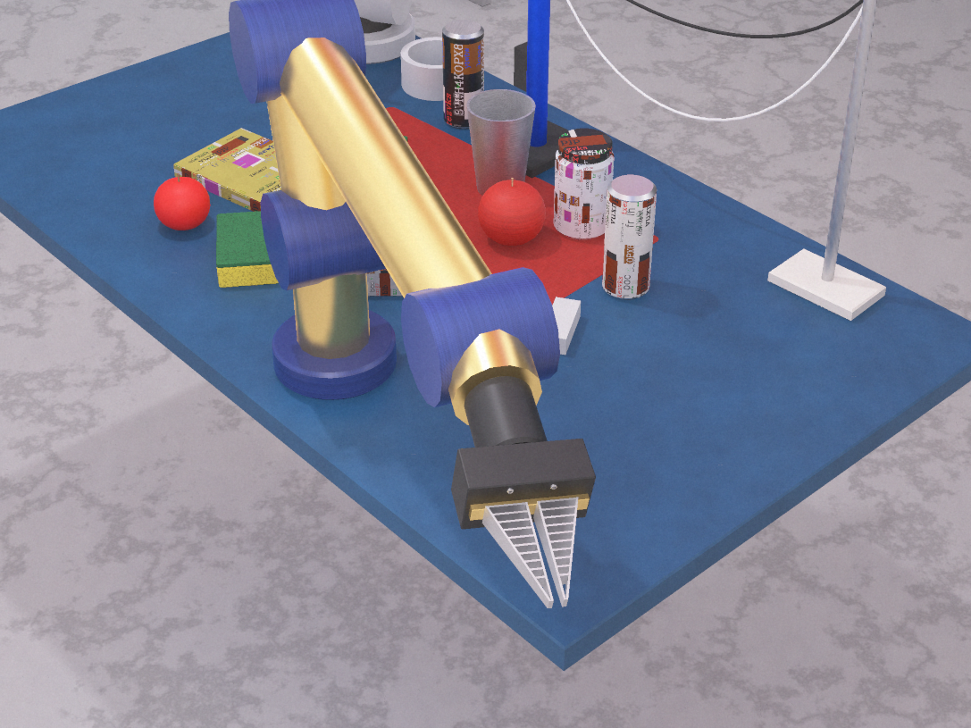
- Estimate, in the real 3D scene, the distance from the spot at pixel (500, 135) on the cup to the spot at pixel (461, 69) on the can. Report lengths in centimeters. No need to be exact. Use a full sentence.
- The spot at pixel (500, 135) on the cup and the spot at pixel (461, 69) on the can are 19 cm apart.
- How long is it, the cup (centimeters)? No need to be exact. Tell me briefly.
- The longest visible dimension of the cup is 11 cm.
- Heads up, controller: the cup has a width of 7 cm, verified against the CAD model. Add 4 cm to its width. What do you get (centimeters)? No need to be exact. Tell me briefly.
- It works out to 11 cm.
